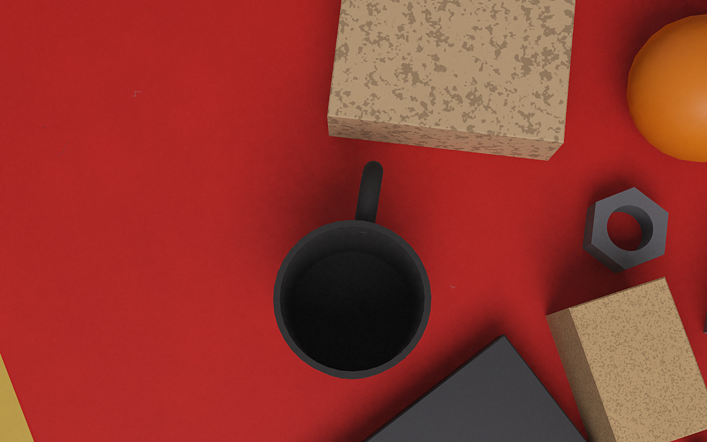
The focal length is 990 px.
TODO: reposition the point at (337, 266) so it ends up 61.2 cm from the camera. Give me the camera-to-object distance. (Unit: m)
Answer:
0.531 m
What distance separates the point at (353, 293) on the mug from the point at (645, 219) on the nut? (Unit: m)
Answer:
0.161 m
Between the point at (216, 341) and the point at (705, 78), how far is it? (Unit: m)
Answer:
0.283 m
